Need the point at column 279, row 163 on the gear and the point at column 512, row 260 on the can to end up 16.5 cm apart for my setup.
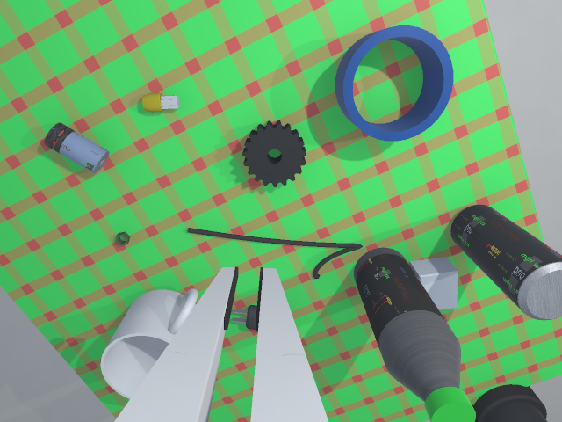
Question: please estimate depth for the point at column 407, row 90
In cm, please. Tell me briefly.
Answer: The depth is 36.9 cm.

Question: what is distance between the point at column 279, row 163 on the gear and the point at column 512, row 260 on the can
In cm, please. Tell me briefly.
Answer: Roughly 21.7 cm.

